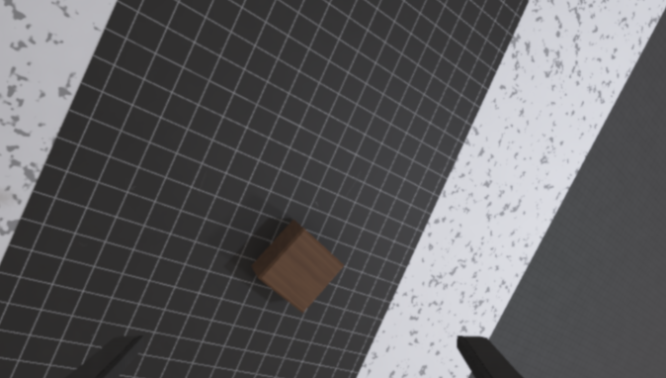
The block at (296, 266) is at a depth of 24 cm.
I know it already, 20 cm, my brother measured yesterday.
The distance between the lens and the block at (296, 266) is 20 cm.
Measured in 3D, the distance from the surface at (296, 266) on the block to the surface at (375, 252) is 6 cm.
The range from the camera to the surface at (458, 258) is 27 cm.
